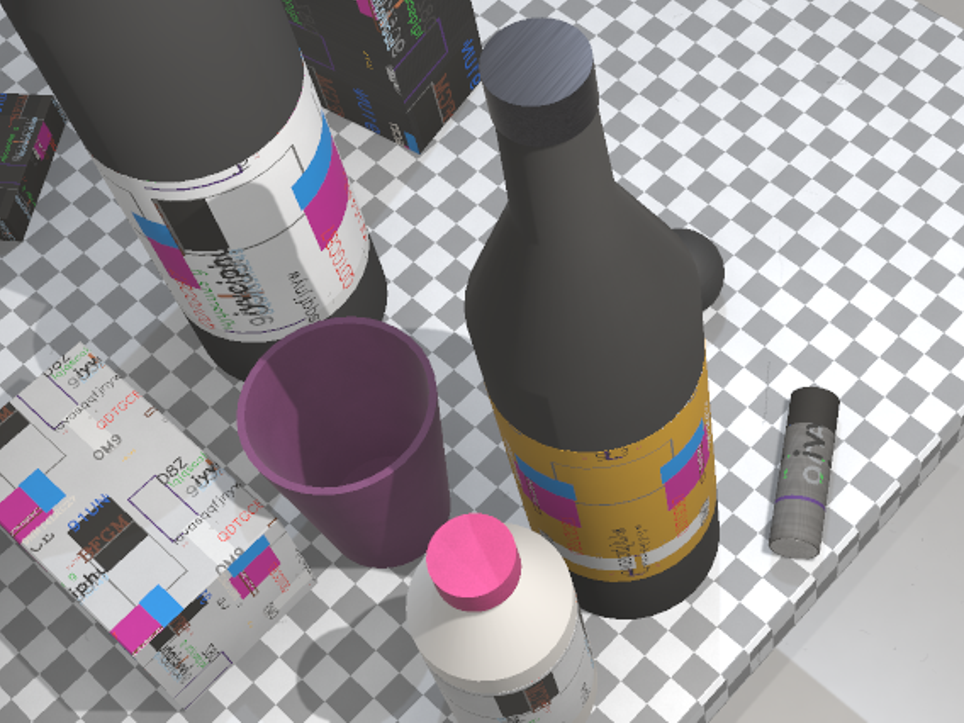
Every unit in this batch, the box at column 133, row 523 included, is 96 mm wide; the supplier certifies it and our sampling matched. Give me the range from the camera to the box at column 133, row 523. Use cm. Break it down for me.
Real size = 9.6 cm, as given
Opposite edges: (62, 587), (199, 450)
Apparent size = √((199 - 62)² + (587 - 450)²) = 194 px
Focal length ≈ 1650 px
Depth = focal length × real size / apparent size = 1650 × 9.6 / 194 = 81.6 cm
